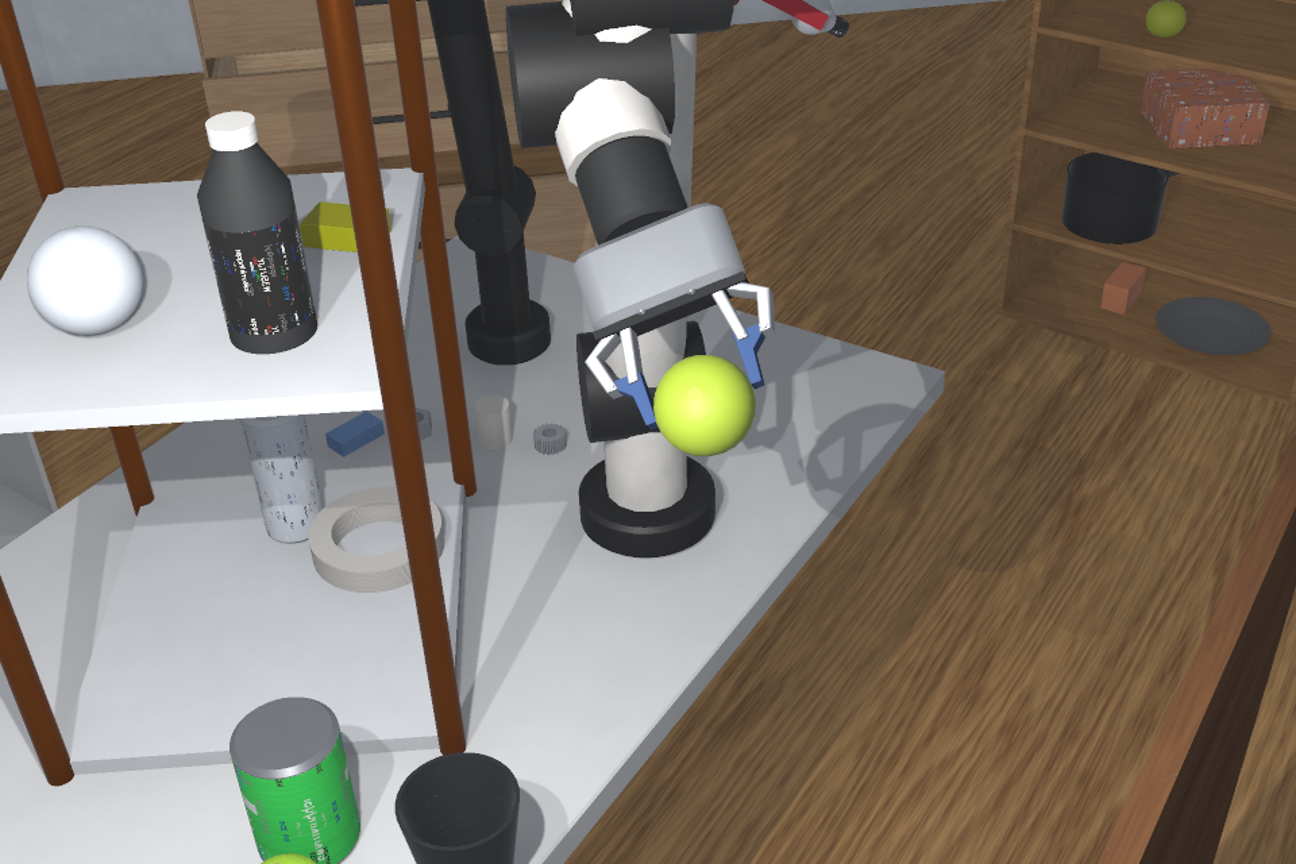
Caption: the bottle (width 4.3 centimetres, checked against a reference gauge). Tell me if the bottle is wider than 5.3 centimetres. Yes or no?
no

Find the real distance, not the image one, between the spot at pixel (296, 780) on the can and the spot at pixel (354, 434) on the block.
Straight line: 39 centimetres.

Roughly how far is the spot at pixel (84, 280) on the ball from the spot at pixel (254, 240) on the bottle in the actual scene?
It comes to 9.2 centimetres.

